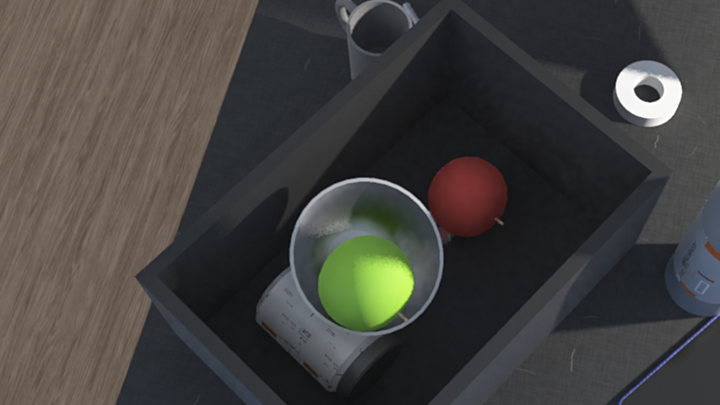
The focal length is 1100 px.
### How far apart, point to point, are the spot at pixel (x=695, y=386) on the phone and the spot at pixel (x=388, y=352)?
29.3 cm

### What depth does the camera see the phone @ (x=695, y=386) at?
101.6 cm

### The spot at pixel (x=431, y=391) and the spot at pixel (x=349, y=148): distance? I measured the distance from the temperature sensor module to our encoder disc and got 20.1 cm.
24.2 cm

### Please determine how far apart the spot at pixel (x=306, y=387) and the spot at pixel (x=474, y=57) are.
34.9 cm

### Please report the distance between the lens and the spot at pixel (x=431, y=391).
103.1 cm

